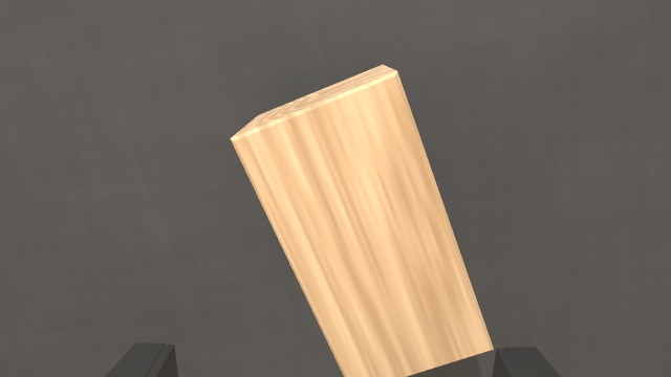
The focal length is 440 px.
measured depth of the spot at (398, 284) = 3.4 inches
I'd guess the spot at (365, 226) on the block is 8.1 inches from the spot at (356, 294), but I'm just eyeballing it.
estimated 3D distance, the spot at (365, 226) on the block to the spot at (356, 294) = 0.6 inches
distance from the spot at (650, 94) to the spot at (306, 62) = 3.1 inches
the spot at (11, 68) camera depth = 4 inches
